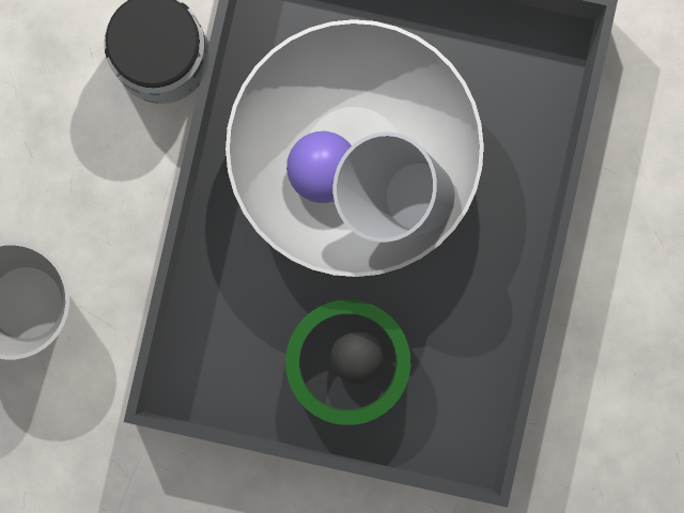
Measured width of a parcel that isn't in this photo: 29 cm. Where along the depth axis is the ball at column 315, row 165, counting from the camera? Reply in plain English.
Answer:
Roughly 159 cm from the viewpoint.
